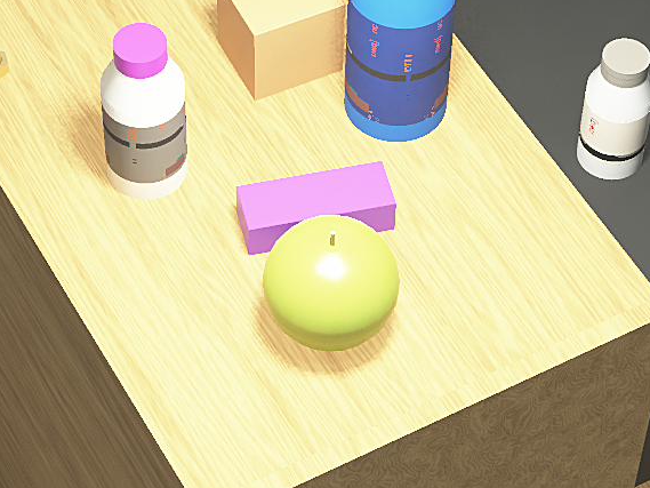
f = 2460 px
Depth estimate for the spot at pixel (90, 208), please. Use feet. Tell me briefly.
Depth: 5 ft.
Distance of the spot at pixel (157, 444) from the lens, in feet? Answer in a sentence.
It's about 4 ft away.
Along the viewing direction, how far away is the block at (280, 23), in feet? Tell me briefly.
About 5 ft.
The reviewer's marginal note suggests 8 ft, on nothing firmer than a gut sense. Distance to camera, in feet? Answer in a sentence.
That's 5 ft.
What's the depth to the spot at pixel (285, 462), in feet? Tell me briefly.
4 ft or so.
